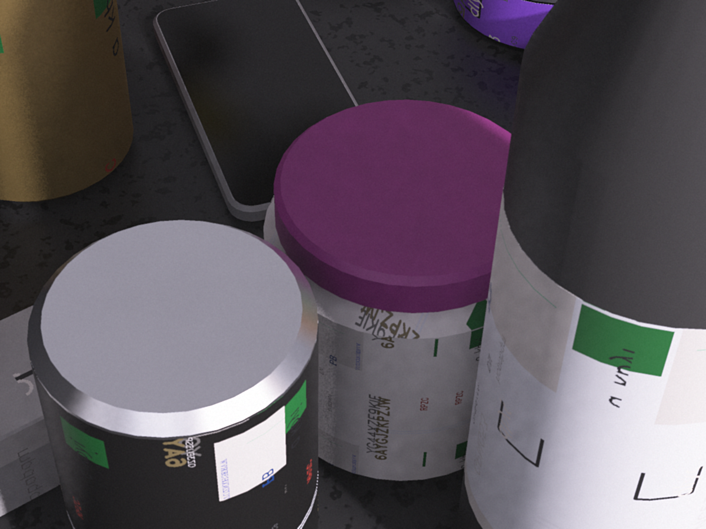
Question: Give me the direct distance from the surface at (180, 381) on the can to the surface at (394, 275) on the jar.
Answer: Roughly 74 mm in a straight line.

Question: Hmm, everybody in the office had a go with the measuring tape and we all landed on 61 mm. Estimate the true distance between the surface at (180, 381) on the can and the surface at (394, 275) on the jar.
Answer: I get 61 mm.

